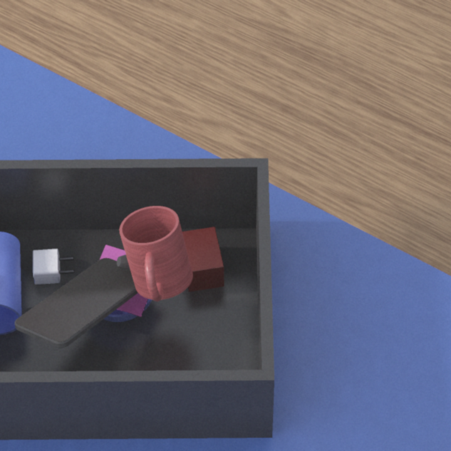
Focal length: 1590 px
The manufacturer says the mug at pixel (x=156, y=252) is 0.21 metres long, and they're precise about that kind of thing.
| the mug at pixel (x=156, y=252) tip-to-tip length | 0.21 metres. |
